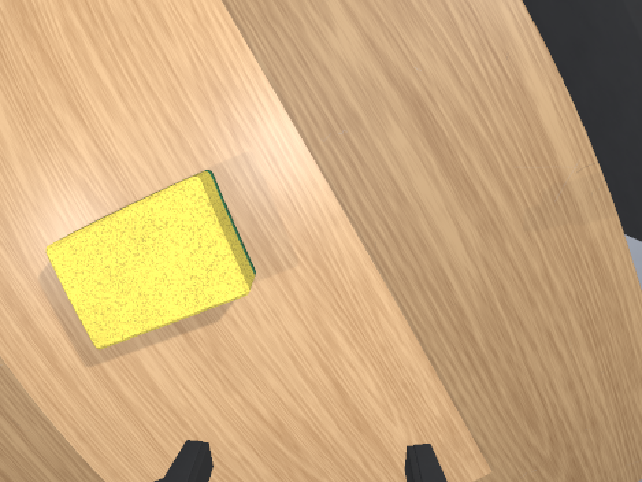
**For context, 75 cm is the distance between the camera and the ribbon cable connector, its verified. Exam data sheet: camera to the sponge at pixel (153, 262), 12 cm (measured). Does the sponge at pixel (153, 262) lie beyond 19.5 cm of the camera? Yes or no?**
no

